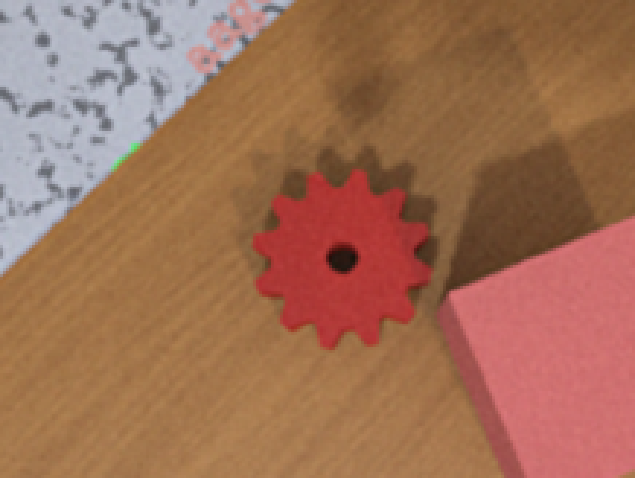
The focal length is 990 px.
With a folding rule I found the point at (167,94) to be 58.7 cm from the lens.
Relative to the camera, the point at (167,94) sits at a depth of 58.7 cm.
